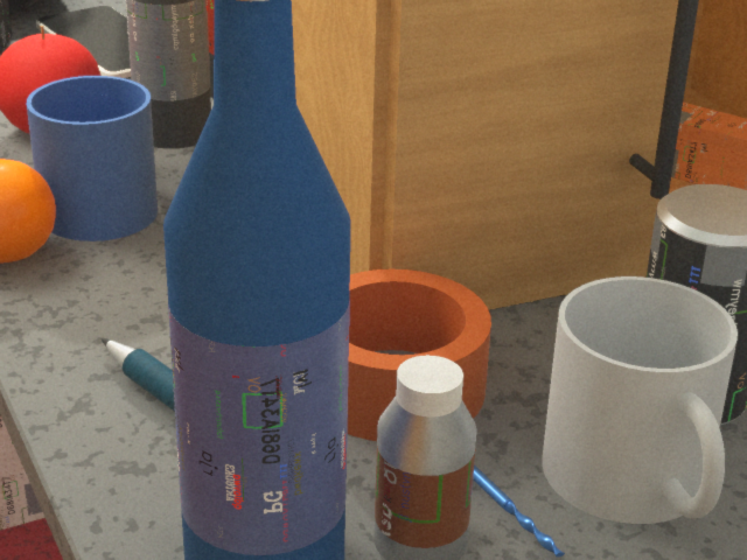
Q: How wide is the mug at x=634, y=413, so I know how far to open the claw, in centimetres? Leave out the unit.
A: 8.5
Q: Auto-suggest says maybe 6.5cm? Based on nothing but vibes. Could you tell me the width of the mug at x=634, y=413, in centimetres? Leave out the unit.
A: 8.5
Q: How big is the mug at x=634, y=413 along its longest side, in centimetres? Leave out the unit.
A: 12.7
